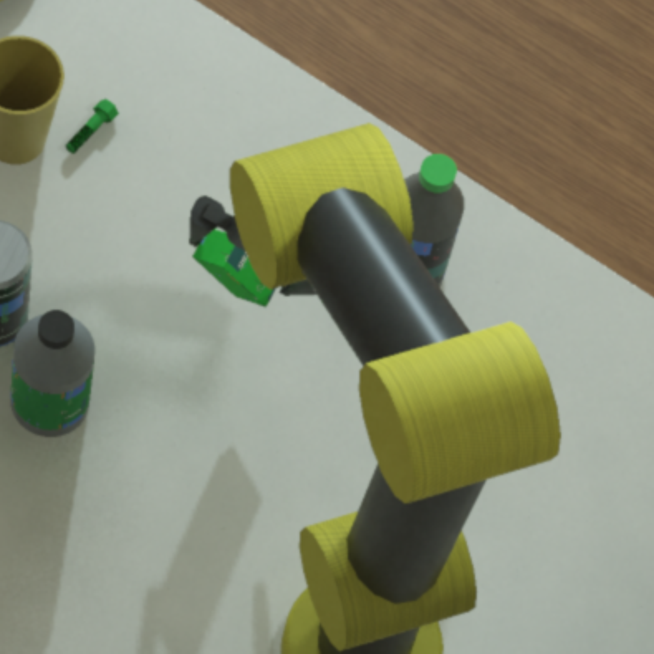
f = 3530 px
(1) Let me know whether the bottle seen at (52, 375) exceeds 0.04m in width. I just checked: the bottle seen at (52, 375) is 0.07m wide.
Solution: yes
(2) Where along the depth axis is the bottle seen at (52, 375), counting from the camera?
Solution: 3.1m
